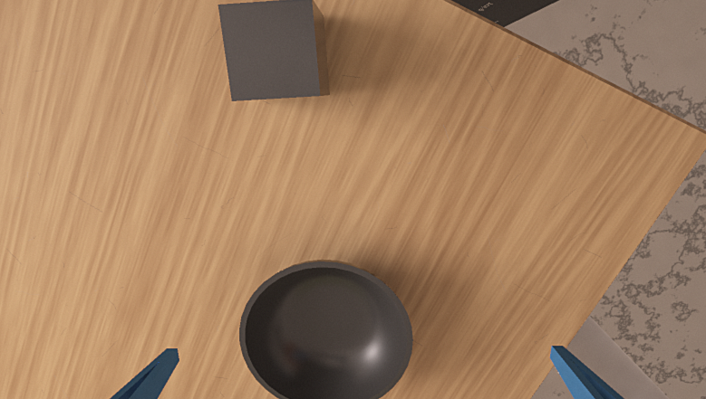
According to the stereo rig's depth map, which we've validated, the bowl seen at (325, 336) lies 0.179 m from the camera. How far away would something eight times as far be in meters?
1.432
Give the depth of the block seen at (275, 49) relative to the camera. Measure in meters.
0.122
